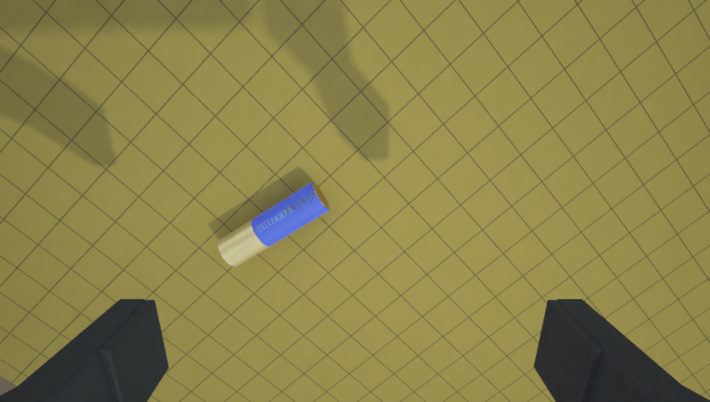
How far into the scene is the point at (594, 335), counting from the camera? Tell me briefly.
The camera is 79 millimetres from the point at (594, 335).

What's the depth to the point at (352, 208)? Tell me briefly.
About 163 millimetres from the camera.

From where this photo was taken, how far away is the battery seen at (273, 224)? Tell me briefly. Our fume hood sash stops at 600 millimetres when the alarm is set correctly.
Around 149 millimetres.

